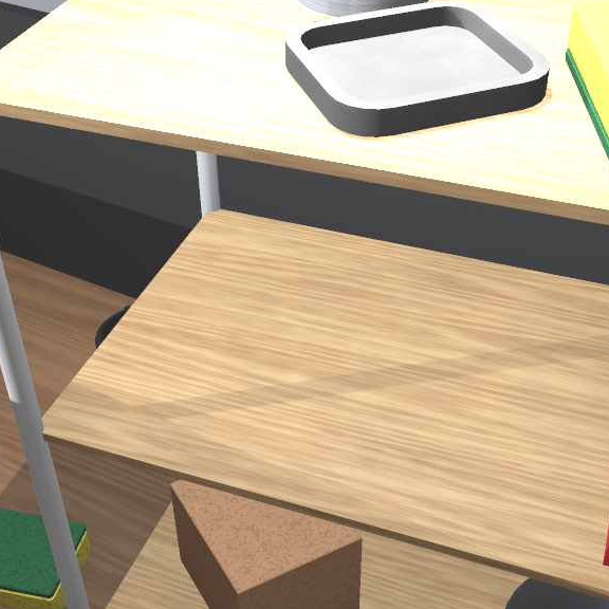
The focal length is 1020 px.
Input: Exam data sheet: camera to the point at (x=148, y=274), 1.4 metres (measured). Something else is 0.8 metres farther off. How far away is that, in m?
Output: 2.2 metres
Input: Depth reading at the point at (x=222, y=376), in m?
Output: 0.62 metres
